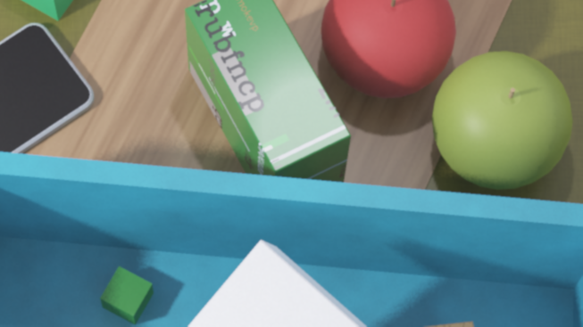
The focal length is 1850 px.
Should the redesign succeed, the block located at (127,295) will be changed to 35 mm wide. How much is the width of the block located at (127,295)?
25 mm
